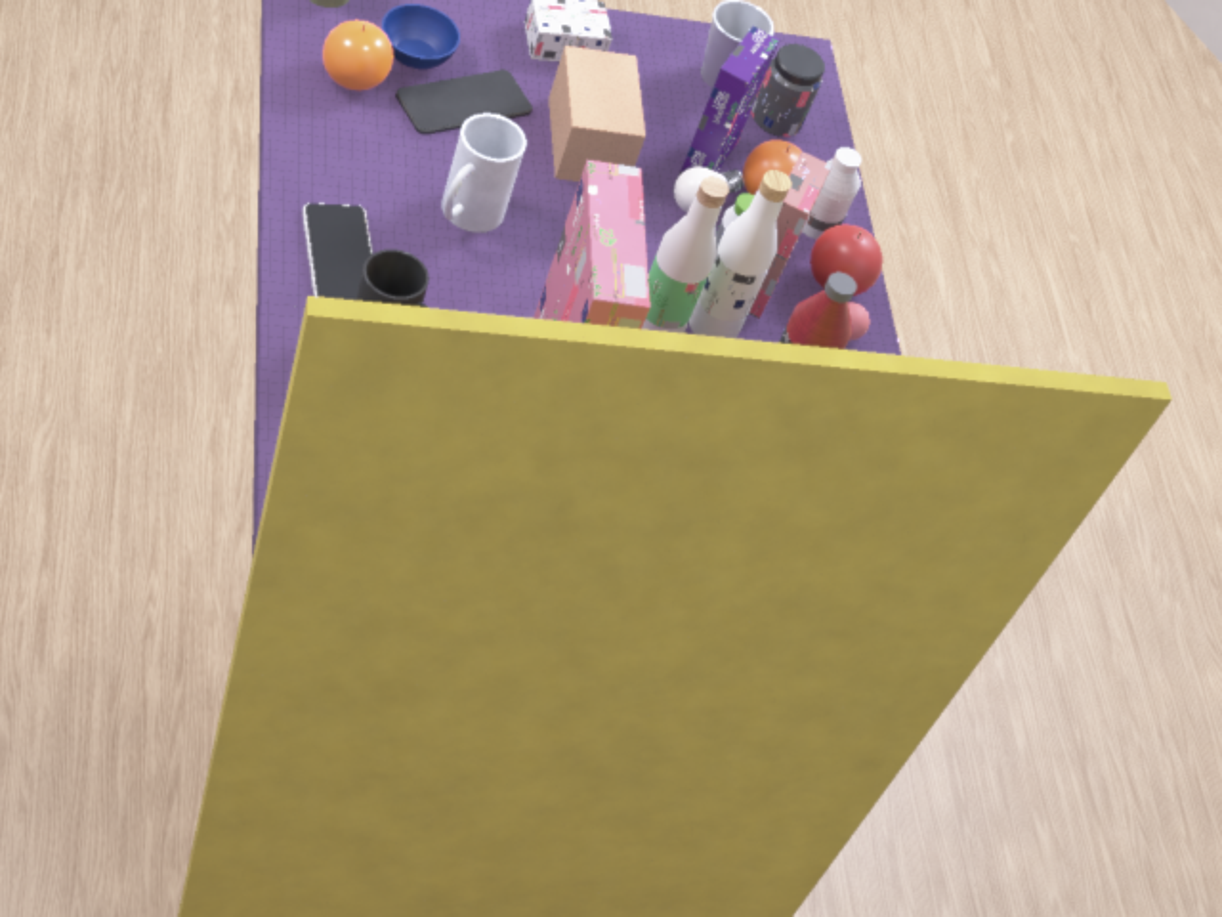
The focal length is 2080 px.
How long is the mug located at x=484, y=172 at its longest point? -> Roughly 0.13 meters.
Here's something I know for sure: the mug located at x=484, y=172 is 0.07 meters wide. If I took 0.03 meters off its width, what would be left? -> It works out to 0.04 meters.
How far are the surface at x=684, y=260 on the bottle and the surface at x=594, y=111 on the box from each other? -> I get 0.3 meters.
